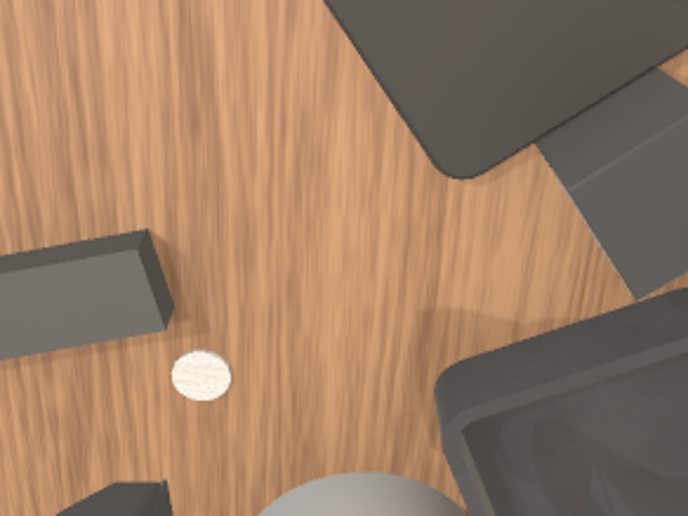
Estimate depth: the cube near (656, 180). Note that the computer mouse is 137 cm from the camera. 19 cm.
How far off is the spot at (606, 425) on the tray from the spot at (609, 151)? 12 cm.
